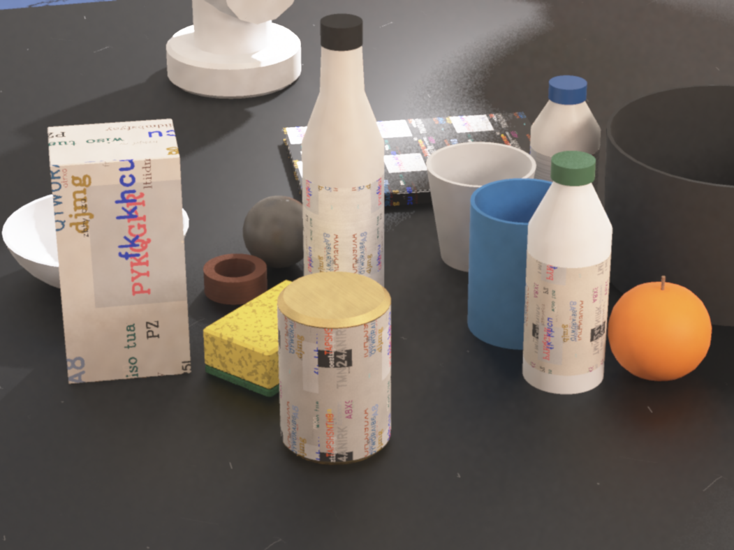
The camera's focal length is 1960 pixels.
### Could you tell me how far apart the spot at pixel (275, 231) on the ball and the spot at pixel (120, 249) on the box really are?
0.6 ft

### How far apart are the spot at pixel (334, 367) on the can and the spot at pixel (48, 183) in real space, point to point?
1.7 ft

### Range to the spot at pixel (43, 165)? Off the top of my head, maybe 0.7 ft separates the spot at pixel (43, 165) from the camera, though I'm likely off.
5.7 ft

